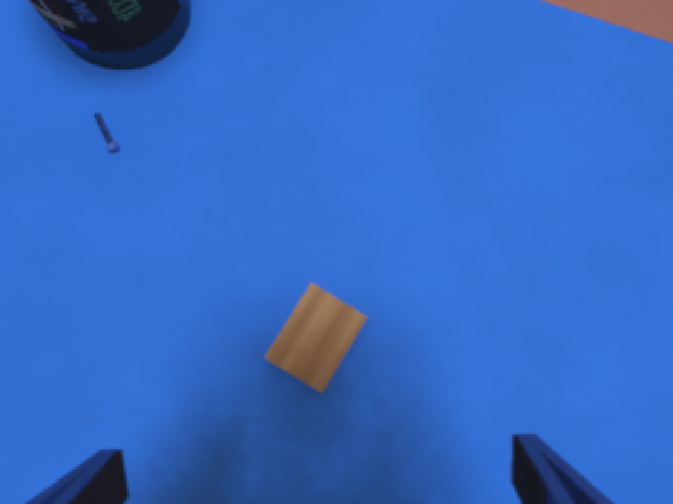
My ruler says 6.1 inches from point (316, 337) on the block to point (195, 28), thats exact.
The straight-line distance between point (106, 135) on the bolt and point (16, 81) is 1.9 inches.
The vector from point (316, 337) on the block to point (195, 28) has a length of 6.1 inches.
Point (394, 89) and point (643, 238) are 5.5 inches apart.
